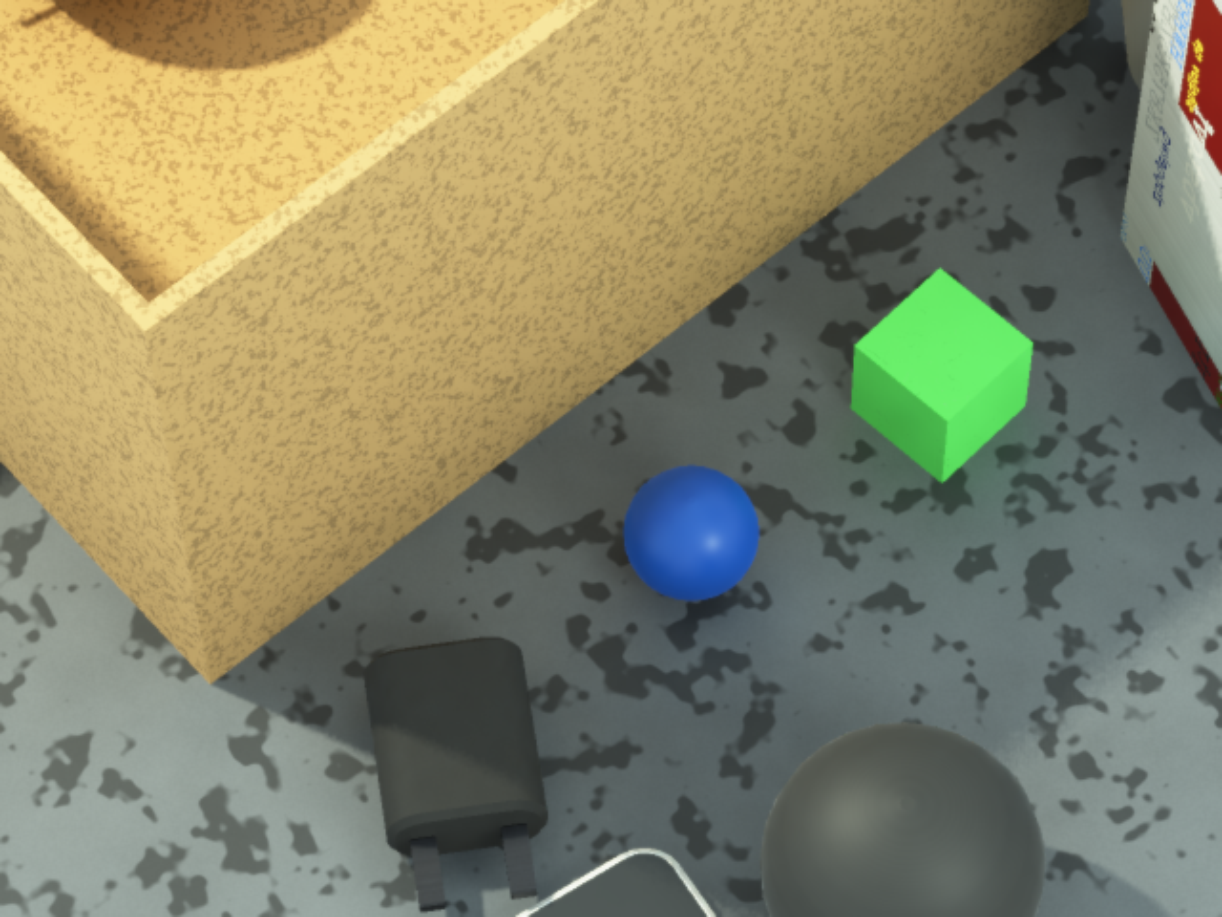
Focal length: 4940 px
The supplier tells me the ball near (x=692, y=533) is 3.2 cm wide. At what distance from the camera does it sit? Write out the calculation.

True span ≈ 3.2 cm (your figure)
Opposite edges: (625, 533), (757, 533)
Apparent span = 757 - 625 = 132 px
Distance = focal length × true span / apparent span = 4940 × 3.2 / 132 = 119.8 cm
